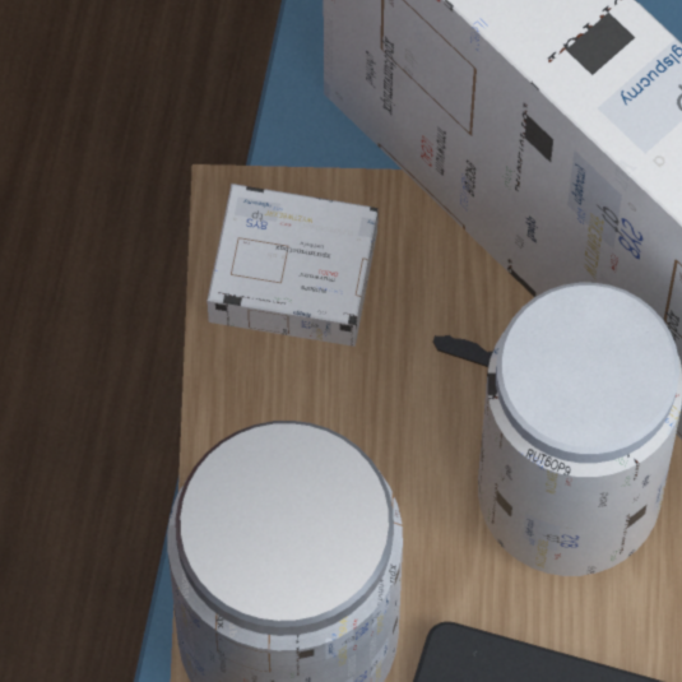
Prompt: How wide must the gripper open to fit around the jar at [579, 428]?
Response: 0.07 m.

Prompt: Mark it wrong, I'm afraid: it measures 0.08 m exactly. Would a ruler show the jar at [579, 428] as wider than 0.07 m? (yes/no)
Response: Yes.

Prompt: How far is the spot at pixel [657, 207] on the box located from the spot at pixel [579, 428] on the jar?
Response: 0.1 m.

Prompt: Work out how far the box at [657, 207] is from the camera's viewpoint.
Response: 1.85 m.

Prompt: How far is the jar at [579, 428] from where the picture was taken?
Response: 1.87 m.

